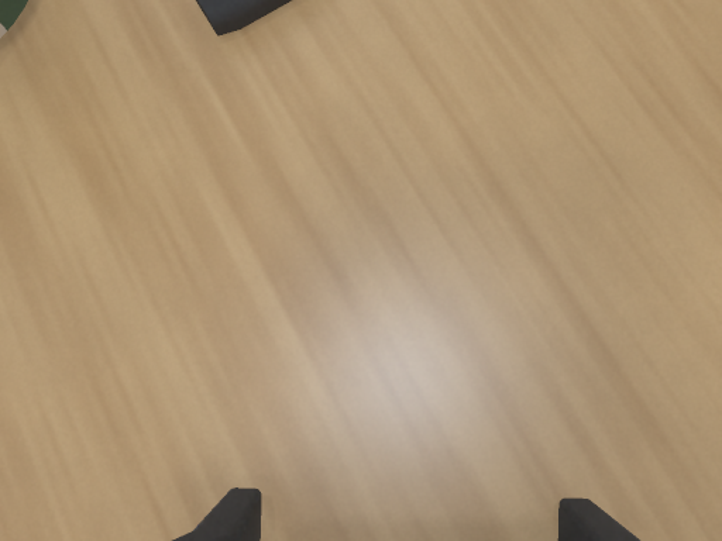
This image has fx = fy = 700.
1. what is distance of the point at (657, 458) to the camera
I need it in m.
It's roughly 0.149 m from the lens.
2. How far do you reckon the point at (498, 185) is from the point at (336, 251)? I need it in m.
Around 0.042 m, point to point.
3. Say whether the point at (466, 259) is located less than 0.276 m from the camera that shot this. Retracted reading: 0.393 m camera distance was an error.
yes
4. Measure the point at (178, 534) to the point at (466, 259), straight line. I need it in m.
I get 0.089 m.
